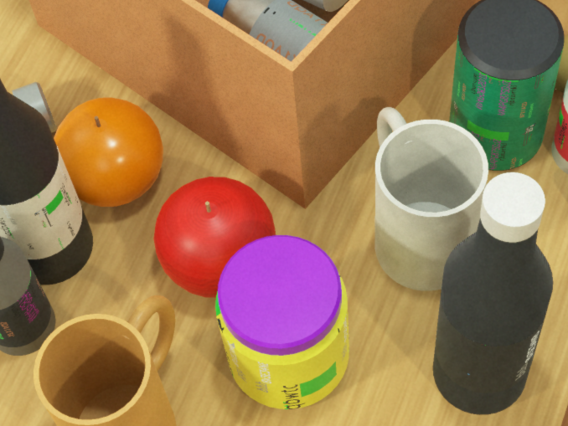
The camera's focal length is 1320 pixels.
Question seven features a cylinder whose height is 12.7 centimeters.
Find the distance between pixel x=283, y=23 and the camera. Depth: 91.5 centimeters.
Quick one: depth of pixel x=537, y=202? Estimated at 64 centimeters.
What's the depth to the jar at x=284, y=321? Roughly 75.8 centimeters from the viewpoint.
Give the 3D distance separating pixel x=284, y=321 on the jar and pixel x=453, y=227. Looks like 12.2 centimeters.
